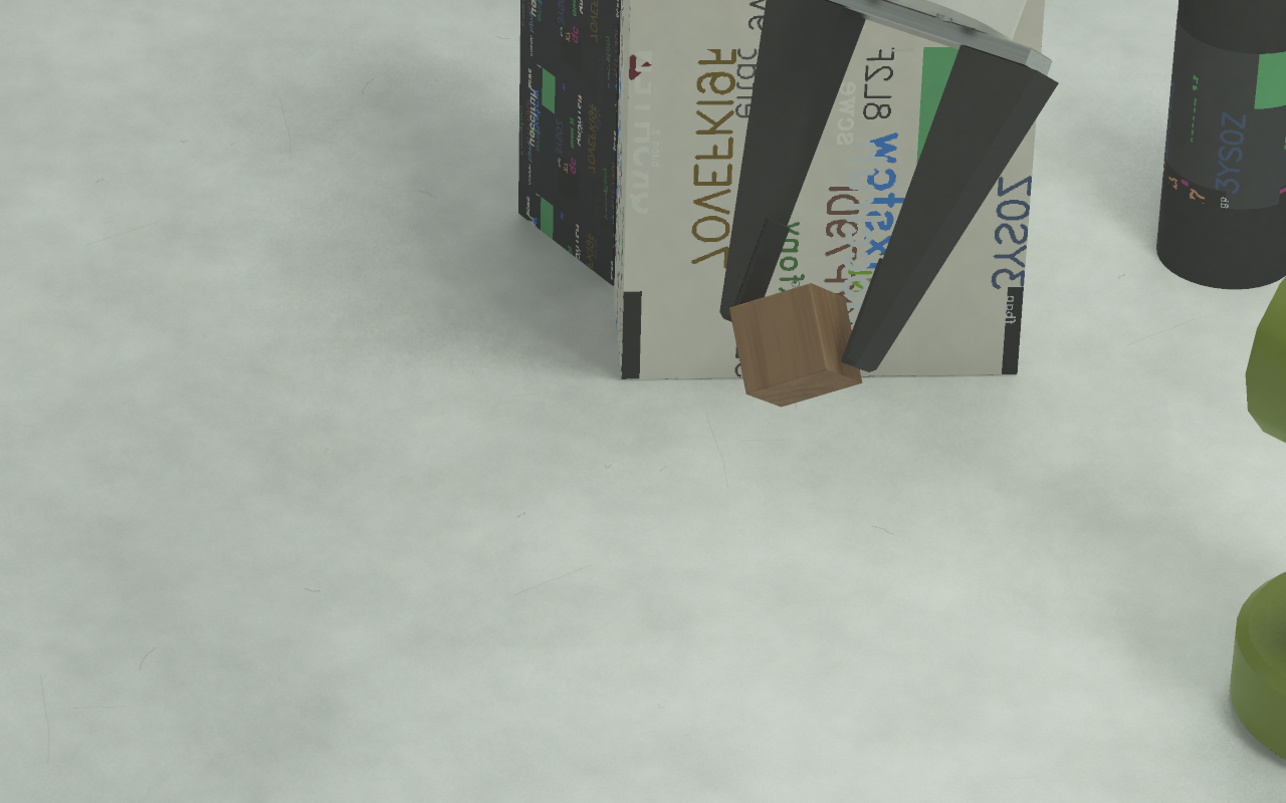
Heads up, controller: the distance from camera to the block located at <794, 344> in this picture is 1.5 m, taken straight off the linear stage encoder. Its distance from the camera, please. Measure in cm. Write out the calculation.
Distance ≈ 150.0 cm (given)
Answer: 150.0 cm
